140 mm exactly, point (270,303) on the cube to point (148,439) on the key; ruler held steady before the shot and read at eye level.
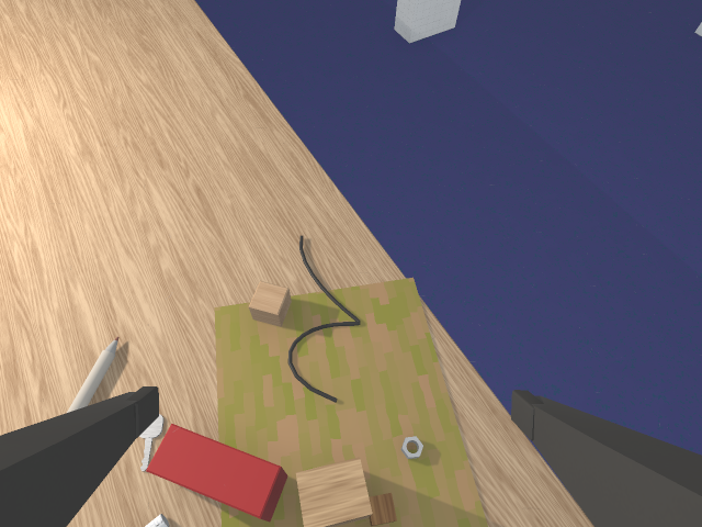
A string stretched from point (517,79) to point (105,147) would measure 1558 mm.
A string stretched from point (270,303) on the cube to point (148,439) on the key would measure 140 mm.
